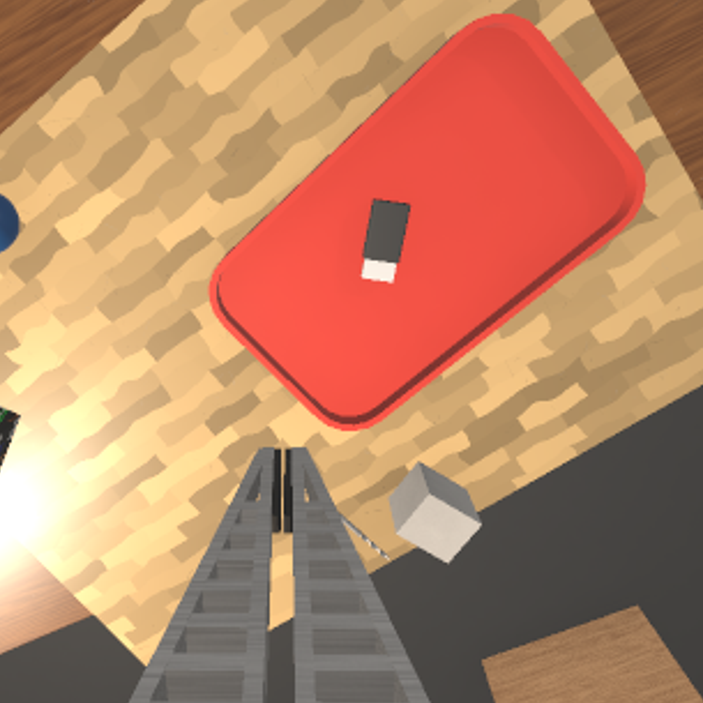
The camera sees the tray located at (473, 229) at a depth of 0.39 m.
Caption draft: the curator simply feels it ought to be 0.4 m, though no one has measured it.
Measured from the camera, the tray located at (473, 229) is 0.39 m away.
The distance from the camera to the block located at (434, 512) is 0.43 m.
